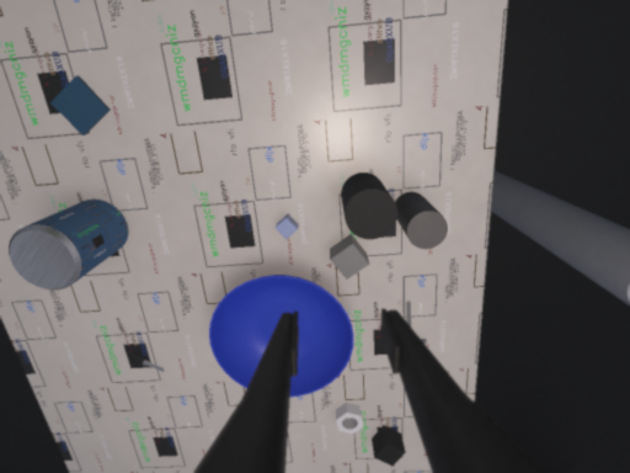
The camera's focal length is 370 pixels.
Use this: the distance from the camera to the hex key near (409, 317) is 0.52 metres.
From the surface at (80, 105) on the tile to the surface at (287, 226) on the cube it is 0.28 metres.
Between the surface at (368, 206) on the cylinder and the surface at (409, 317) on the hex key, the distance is 0.21 metres.
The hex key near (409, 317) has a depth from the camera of 0.52 metres.
